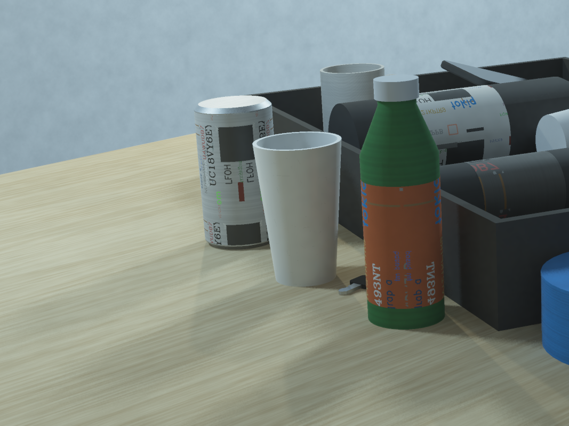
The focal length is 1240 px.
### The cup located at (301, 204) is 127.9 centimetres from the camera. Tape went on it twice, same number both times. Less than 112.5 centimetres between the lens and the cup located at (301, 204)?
no

